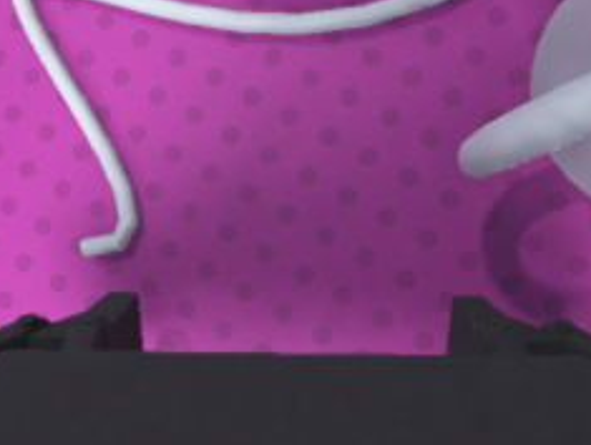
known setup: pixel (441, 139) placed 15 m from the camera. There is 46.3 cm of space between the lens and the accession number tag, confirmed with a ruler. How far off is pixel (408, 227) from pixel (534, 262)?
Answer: 3.9 cm.
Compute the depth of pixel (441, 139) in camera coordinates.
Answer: 15 m can't be right. It looks like about 15.3 cm.
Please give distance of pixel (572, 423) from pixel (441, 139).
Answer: 10.3 cm.
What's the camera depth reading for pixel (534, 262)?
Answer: 14.9 cm.
